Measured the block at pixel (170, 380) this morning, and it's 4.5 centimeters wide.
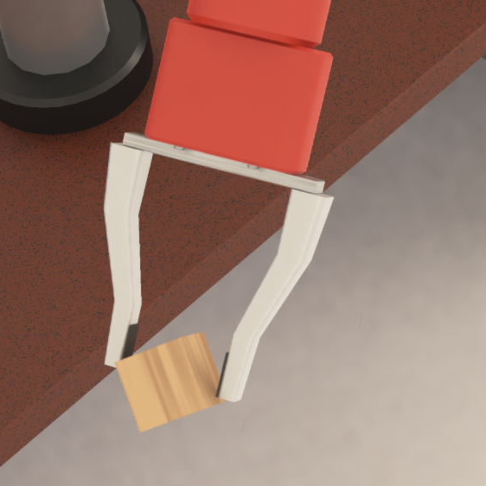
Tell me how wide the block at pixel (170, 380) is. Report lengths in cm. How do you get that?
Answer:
Actual span: about 4.5 cm (given)
So the width is 4.5 cm.
